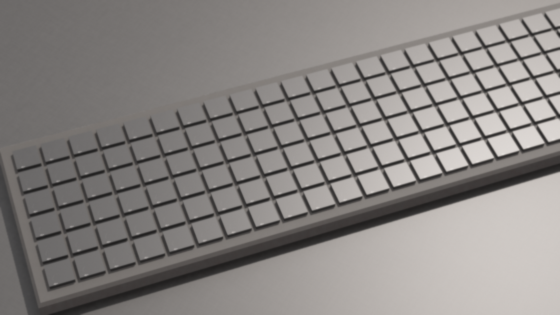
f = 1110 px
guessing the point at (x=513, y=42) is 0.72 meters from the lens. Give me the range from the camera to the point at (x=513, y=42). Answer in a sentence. It's 0.809 meters away.
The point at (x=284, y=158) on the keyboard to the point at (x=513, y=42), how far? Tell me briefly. Roughly 0.198 meters.
